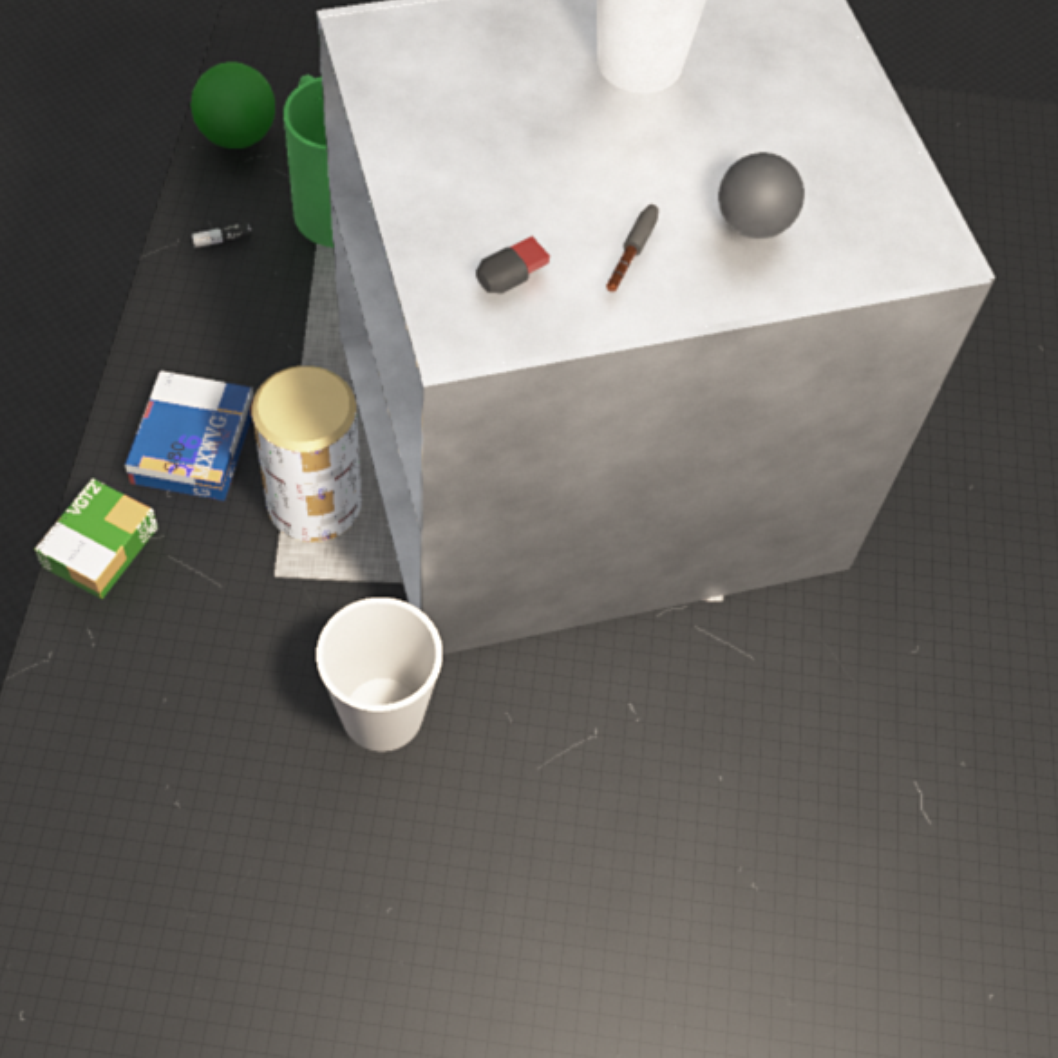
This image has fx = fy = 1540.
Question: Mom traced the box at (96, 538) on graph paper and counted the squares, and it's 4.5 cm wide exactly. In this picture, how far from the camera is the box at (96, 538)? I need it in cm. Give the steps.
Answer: True span = 4.5 cm (your figure)
Opposite edges: (65, 513), (129, 563)
Span in the image = sqrt((129 - 65)**2 + (563 - 513)**2) = 81 px
Depth = focal length * true span / span in the image = 1540 * 4.5 / 81 = 85.6 cm
